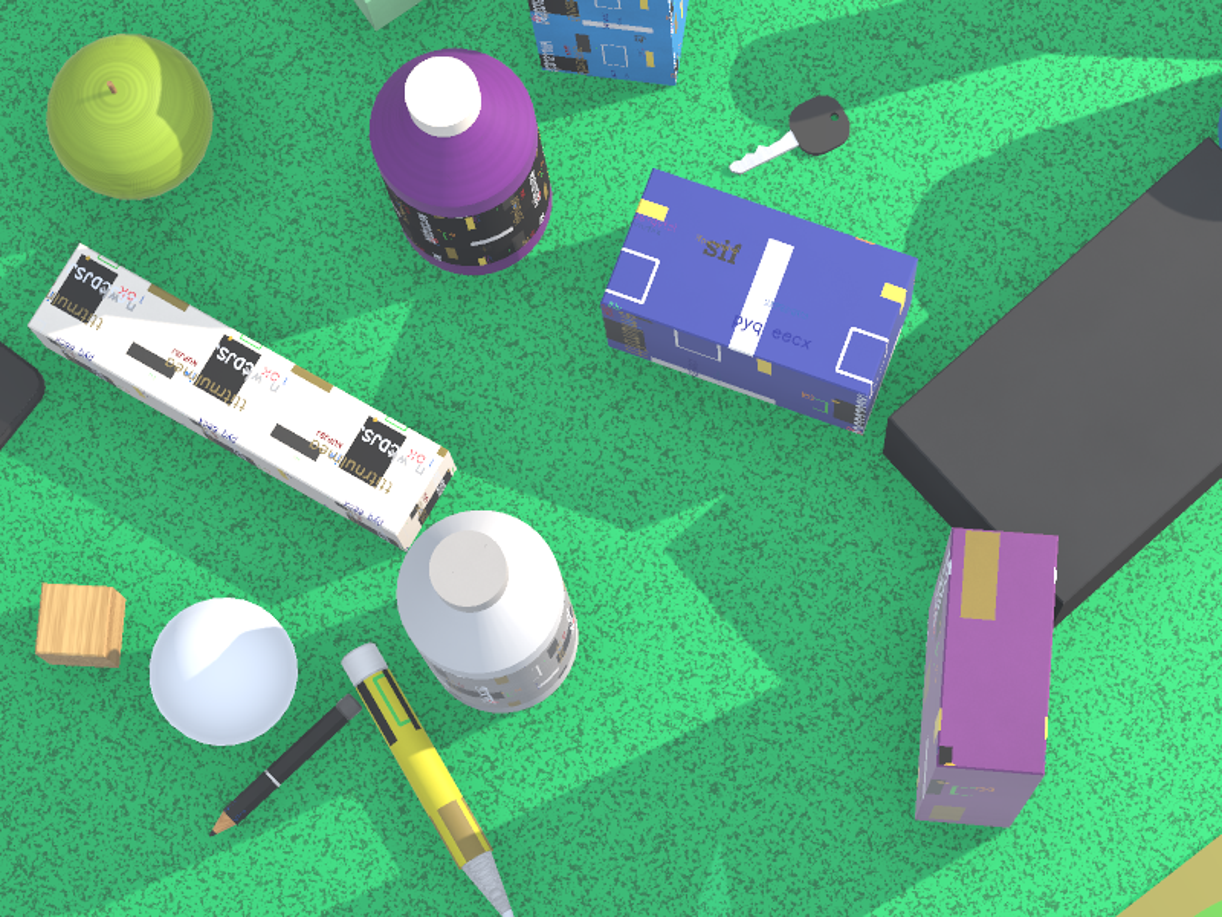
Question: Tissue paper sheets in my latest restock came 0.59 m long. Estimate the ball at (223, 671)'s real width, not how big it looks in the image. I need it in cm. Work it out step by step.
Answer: Distance ≈ 131.3 cm
Endpoints: (150, 671), (297, 671)
Apparent size = 297 − 150 = 147 px
Focal length ≈ 3120 px
Actual size = distance × apparent size / focal length = 131.3 × 147 / 3120 = 6.2 cm
